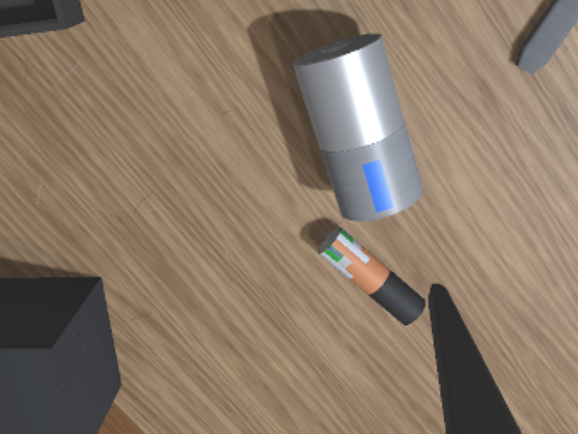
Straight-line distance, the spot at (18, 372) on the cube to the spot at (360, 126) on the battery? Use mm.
about 159 mm

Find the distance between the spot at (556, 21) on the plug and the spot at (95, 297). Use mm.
about 216 mm

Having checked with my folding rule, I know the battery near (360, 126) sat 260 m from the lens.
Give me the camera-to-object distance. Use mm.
It looks closer to 257 mm, so I'd double-check that 260 m.

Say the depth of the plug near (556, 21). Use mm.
about 263 mm

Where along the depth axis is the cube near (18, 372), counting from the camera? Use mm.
about 281 mm

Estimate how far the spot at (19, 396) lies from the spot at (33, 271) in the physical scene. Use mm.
about 65 mm

